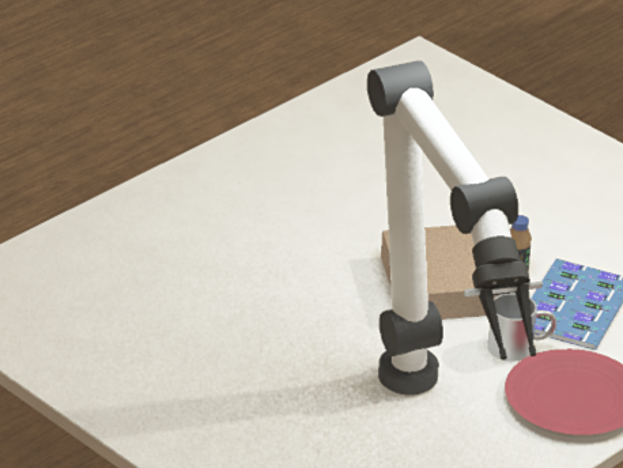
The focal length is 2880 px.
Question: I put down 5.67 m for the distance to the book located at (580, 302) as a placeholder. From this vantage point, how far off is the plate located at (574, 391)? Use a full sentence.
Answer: The camera sees the plate located at (574, 391) at a depth of 4.7 m.

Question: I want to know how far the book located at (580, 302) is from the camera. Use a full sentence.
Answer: The range from the camera to the book located at (580, 302) is 4.89 m.

